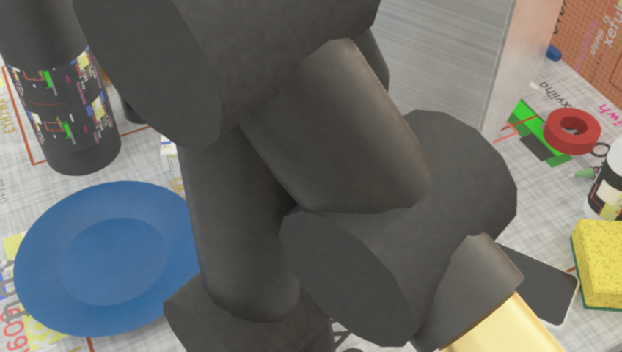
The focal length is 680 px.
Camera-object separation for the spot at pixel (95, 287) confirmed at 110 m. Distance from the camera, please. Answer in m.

Roughly 0.68 m. The 110 m figure must have the wrong number or unit.

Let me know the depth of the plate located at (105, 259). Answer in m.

The plate located at (105, 259) sits about 0.7 m away.

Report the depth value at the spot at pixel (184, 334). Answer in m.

It's roughly 0.54 m from the lens.

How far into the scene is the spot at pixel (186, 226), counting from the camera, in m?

Around 0.71 m.

